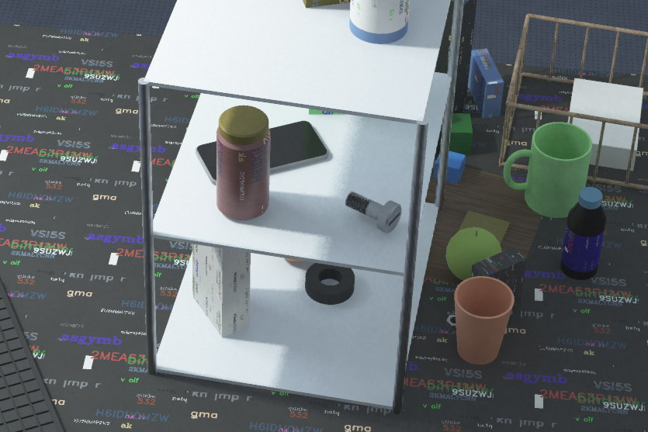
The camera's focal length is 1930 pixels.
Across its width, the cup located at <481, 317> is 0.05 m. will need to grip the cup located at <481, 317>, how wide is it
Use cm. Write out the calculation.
Actual size ~ 5.0 cm, as given
No estimate is needed, so the answer is 5.0 cm.
